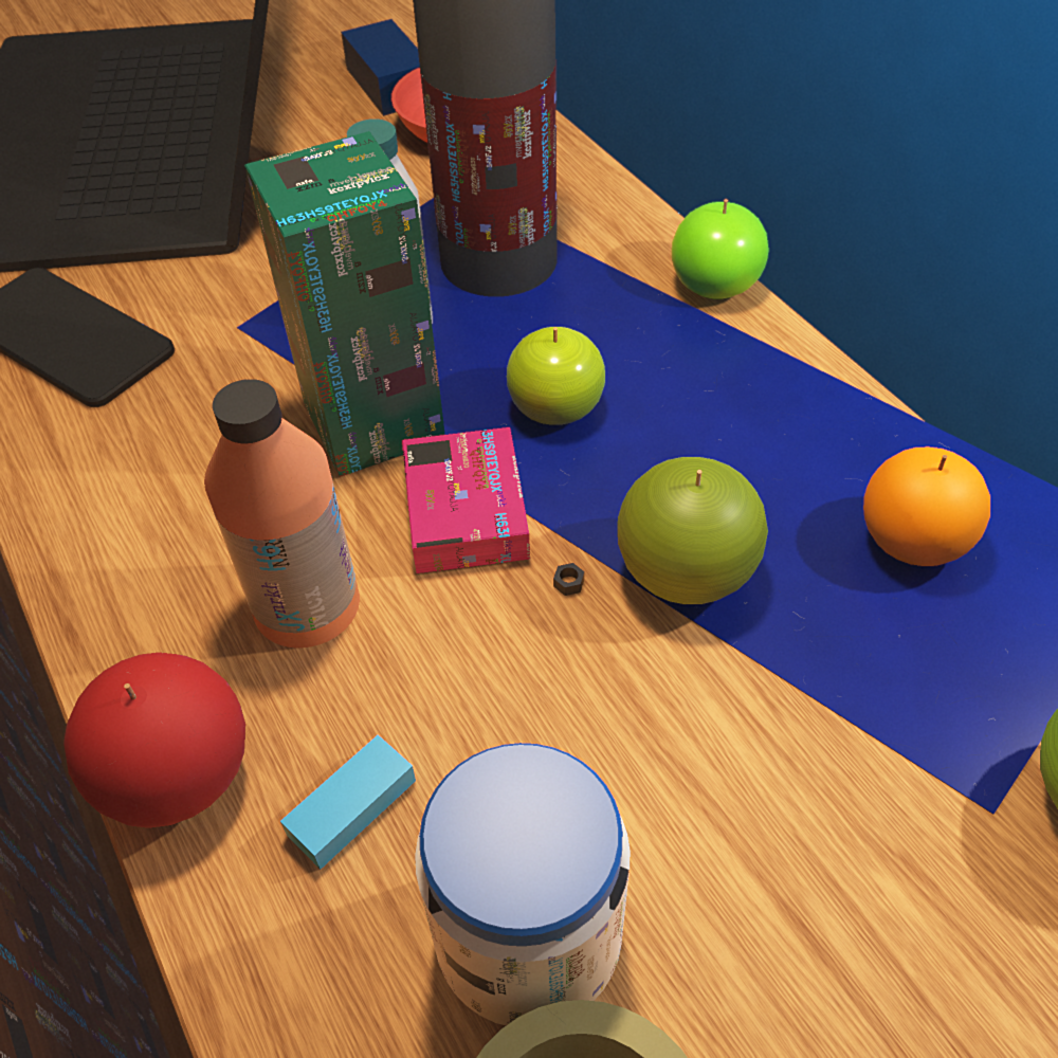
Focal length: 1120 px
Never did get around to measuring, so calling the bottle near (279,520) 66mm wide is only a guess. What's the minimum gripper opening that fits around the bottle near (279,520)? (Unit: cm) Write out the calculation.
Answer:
Distance ≈ 56.3 cm
Edges: (221, 531), (335, 493)
Size in the image = √((335 − 221)² + (531 − 493)²) = 120 px
Real size = distance × size in the image ÷ focal length = 56.3 × 120 ÷ 1120 = 6.0 cm
